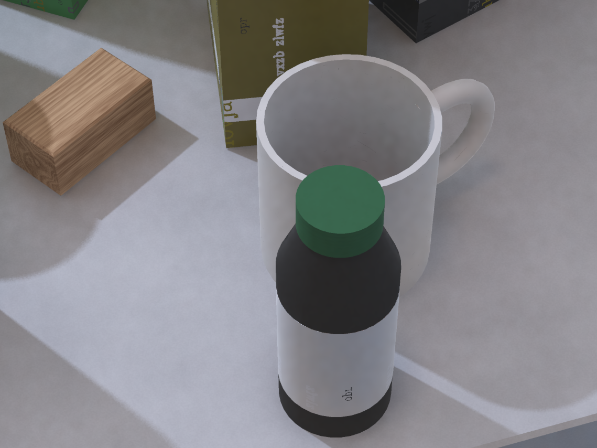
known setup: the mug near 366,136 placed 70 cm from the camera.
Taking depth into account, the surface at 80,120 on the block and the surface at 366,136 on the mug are 14 cm apart.
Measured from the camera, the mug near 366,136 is 70 cm away.
